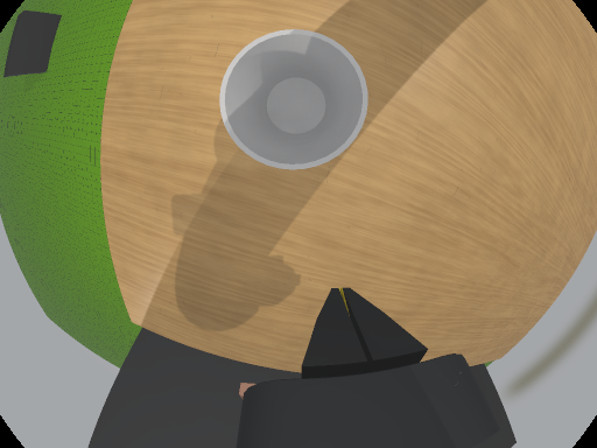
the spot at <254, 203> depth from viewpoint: 20.9 cm.
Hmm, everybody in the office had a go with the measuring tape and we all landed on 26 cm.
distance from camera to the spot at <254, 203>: 26 cm.
